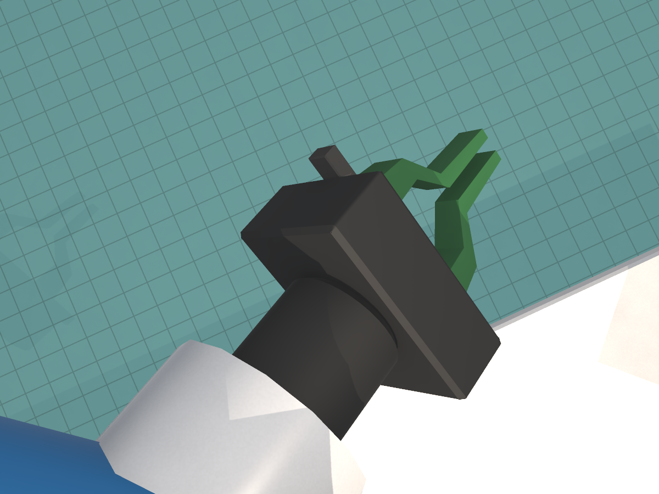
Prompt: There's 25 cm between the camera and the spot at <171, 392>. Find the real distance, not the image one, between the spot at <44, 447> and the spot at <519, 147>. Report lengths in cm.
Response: 122

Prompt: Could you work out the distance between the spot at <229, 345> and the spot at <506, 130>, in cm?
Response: 61

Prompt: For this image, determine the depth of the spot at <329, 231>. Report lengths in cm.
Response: 26

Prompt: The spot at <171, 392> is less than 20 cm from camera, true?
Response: No

